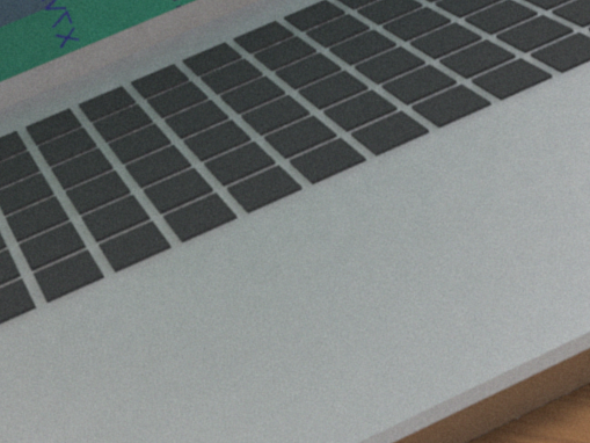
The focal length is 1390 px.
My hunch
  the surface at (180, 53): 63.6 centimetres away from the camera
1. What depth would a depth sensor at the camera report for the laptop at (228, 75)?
43.9 centimetres
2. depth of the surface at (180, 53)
46.8 centimetres
